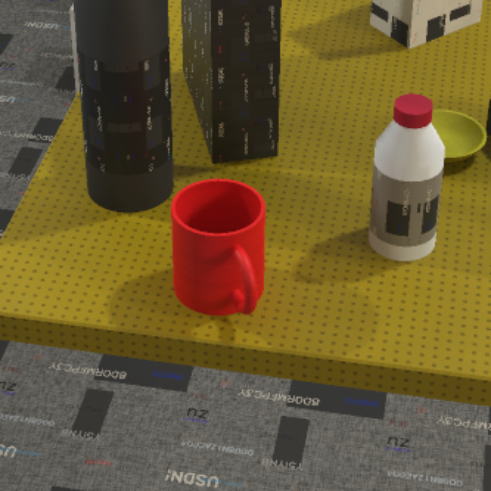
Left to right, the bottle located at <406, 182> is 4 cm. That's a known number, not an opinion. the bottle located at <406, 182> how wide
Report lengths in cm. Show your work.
Actual span ≈ 4.0 cm, as given
There's nothing to calculate: the width is 4.0 cm.
